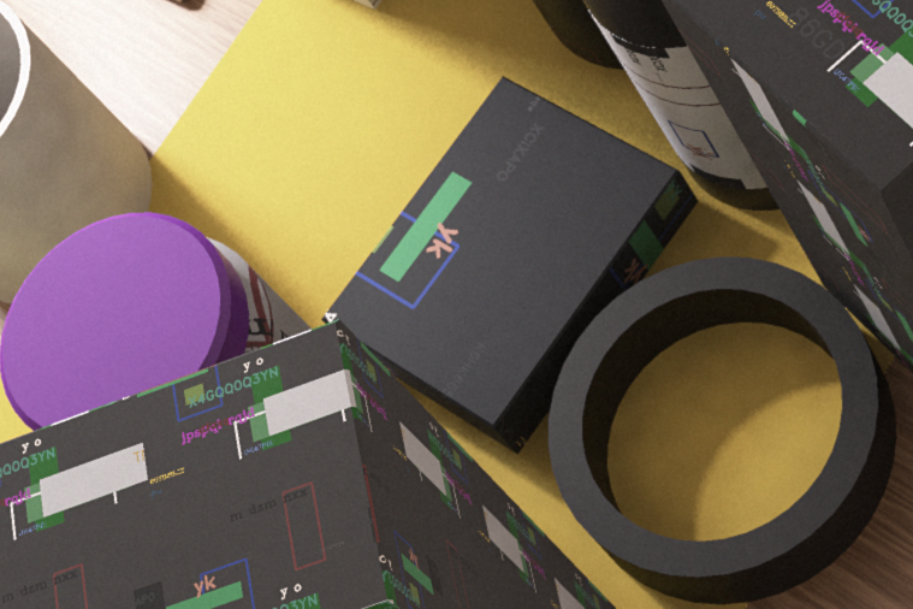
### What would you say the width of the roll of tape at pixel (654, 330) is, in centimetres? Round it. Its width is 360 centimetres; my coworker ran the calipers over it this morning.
I think there's been a mix-up: it looks like 9 centimetres, not 360 centimetres.

